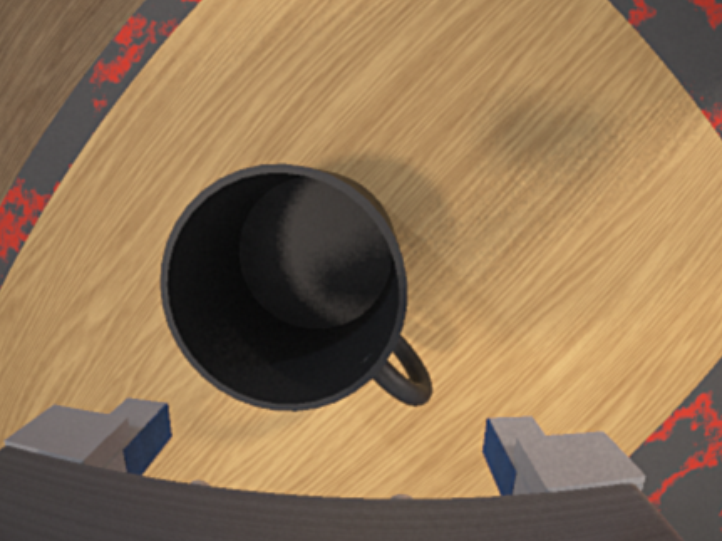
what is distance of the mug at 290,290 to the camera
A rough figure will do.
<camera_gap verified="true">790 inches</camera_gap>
790 inches can't be right. It looks like about 10 inches.
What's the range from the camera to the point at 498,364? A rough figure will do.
~11 inches
